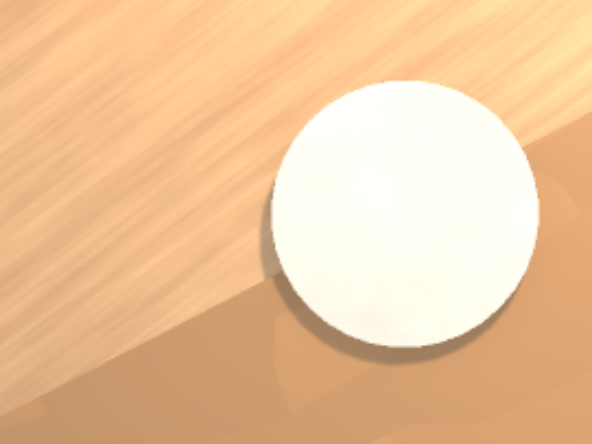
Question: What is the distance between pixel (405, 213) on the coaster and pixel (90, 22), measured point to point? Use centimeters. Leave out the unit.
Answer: 14.3

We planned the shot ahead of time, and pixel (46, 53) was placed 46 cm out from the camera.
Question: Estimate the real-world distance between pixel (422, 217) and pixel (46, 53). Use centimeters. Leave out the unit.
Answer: 16.1

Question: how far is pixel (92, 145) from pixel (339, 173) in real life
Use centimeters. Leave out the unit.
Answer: 9.8

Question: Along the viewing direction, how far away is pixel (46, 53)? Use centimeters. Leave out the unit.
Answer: 46

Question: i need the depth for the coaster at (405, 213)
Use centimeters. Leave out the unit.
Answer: 42.8

